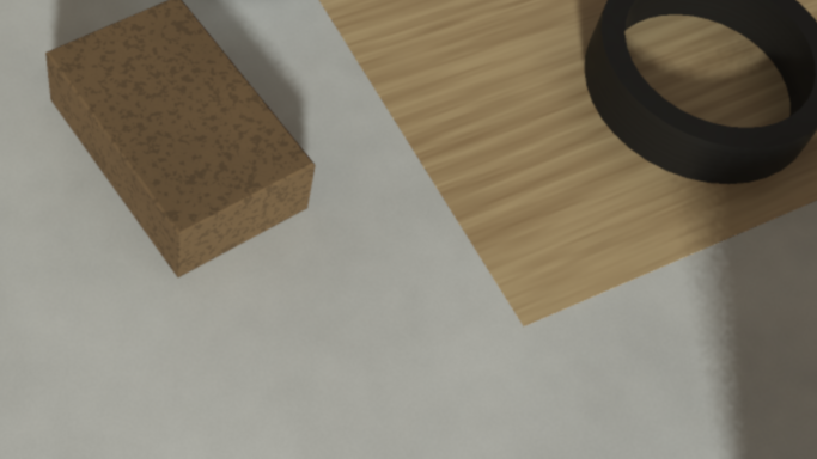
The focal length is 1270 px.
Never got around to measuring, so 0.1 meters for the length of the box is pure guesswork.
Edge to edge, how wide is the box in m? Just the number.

0.059

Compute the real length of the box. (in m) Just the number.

0.091

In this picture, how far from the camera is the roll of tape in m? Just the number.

0.524

